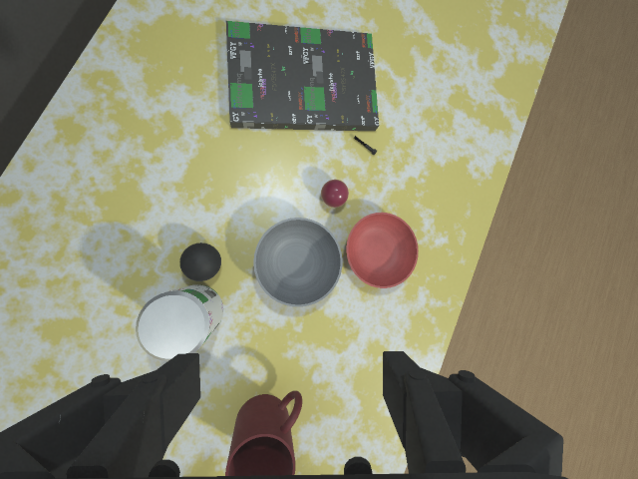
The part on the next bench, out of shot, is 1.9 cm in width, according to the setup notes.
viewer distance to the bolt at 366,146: 47.3 cm.
